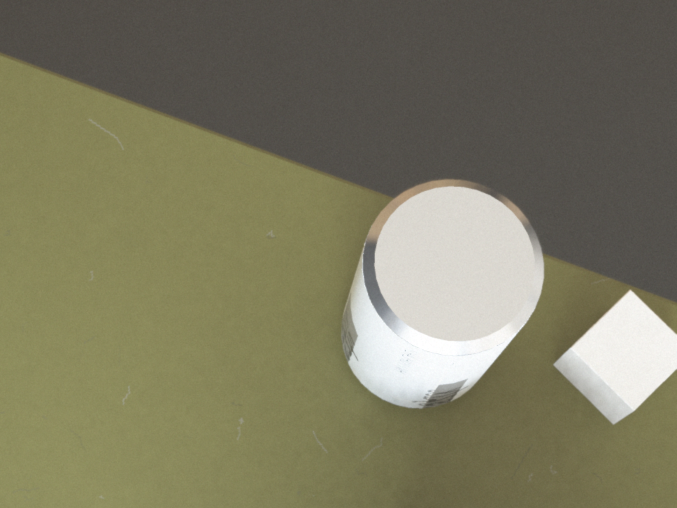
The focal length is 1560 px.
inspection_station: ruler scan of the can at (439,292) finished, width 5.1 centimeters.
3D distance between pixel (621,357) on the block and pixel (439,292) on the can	9.8 centimeters
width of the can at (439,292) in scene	5.1 centimeters
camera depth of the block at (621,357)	51.7 centimeters
